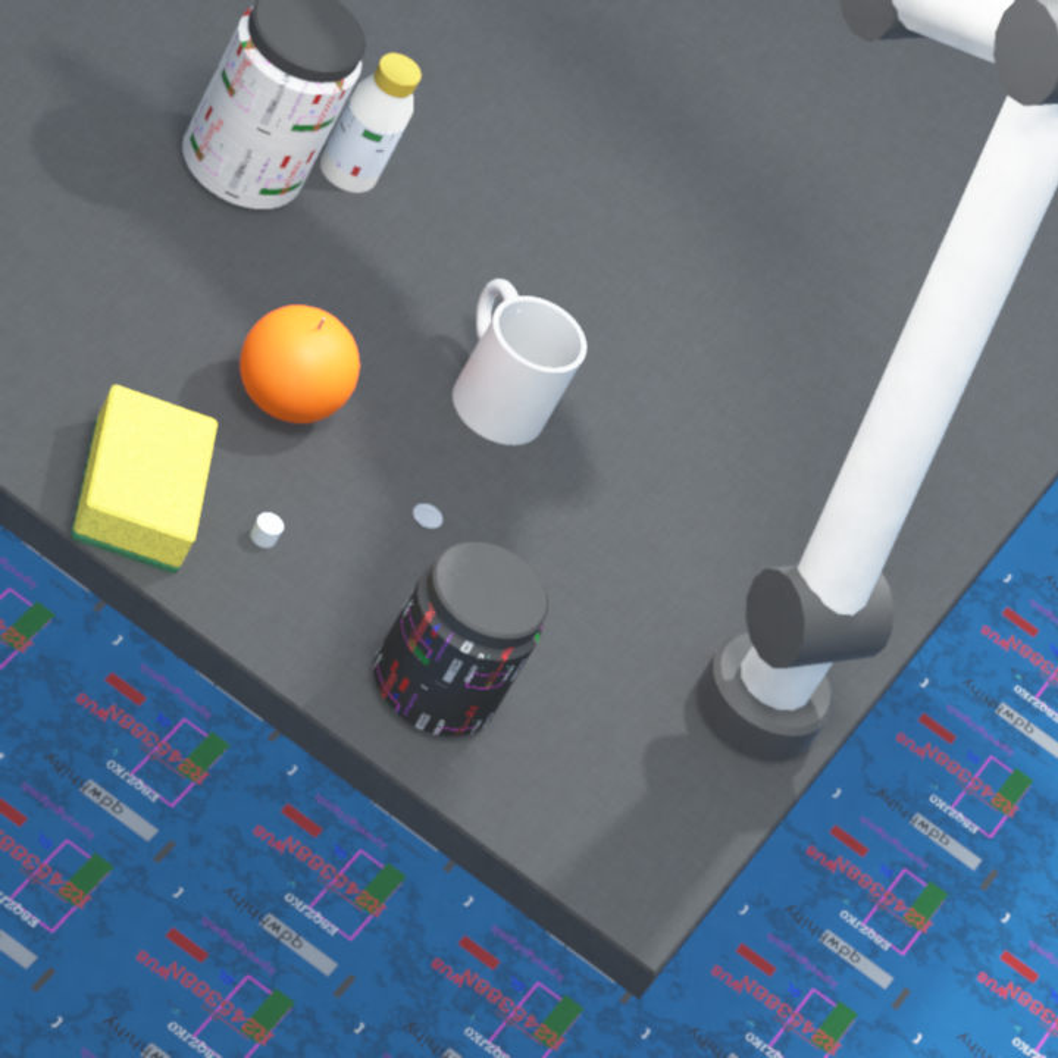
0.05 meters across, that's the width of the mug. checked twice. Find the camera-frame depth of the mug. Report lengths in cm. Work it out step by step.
Physical size: about 5.0 cm (from the question)
Edges: (475, 349), (562, 392)
Size in the image = sqrt((562 - 475)^2 + (392 - 349)^2) = 97 px
Focal length: about 5540 px
Depth = focal length * physical size / size in the image = 5540 * 5.0 / 97 = 285.6 cm
